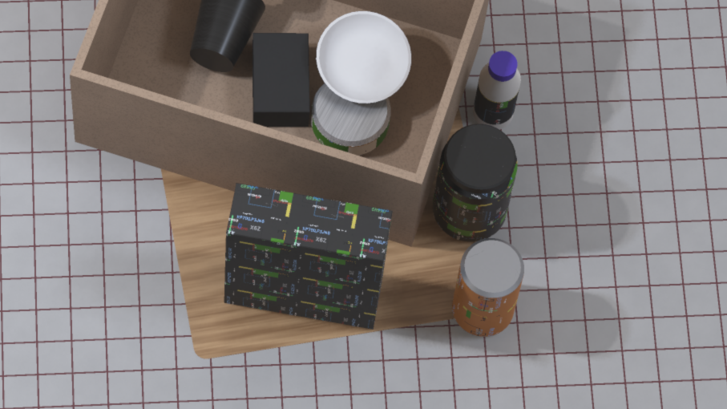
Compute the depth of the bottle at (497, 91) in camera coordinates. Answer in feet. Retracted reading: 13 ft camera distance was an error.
Around 11.3 ft.

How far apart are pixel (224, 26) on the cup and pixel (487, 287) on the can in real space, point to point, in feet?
~1.4 ft

